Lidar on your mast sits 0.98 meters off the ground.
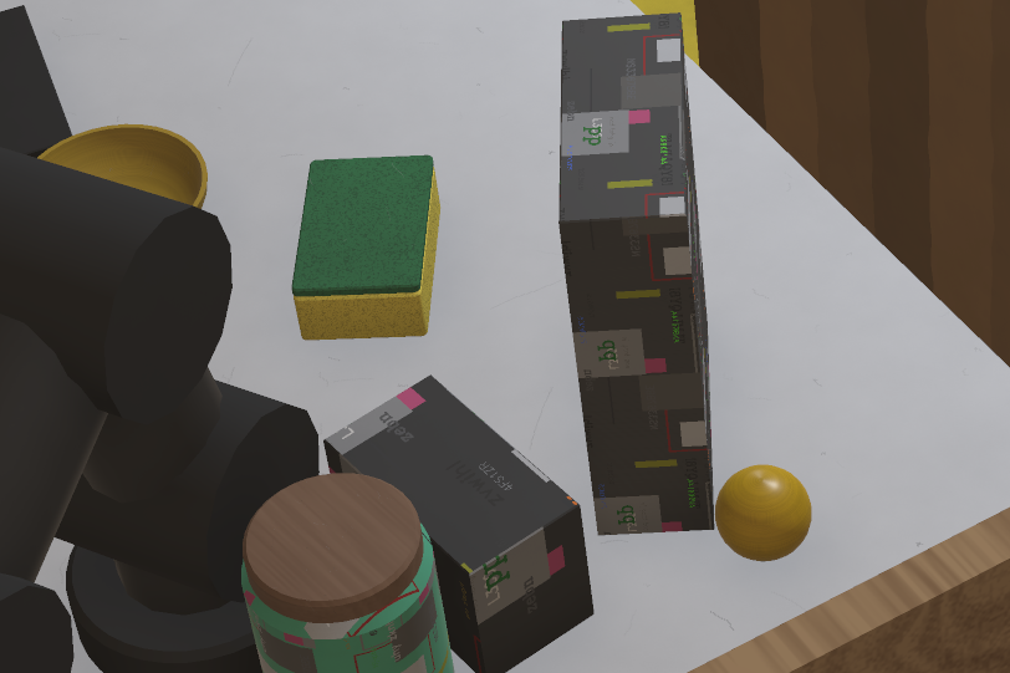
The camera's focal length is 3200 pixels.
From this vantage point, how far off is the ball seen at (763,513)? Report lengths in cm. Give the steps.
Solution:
Actual size ≈ 4.7 cm
Edges: (715, 512), (811, 512)
Size in the image = 811 − 715 = 96 px
Distance from the camera = focal length × actual size / size in the image = 3200 × 4.7 / 96 = 156.7 cm
